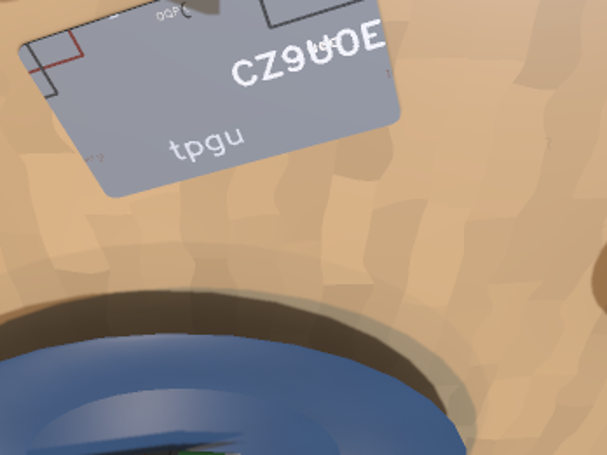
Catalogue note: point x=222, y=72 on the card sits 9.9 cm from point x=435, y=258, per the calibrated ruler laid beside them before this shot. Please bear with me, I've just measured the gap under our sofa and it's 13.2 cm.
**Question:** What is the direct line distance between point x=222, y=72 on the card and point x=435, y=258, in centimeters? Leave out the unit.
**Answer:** 9.9

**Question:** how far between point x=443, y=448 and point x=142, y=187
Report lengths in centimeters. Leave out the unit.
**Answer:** 17.4

